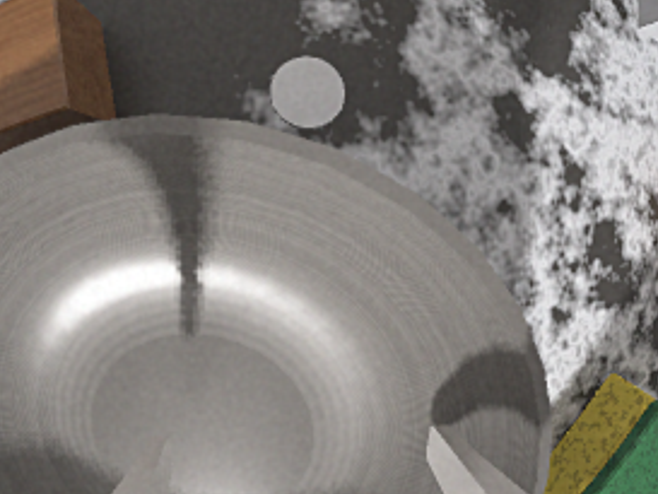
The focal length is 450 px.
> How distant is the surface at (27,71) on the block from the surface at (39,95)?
About 0.7 cm.
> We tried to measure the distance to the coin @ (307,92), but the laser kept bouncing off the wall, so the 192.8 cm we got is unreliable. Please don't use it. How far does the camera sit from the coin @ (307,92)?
About 10.9 cm.
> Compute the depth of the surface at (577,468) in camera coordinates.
About 12 cm.
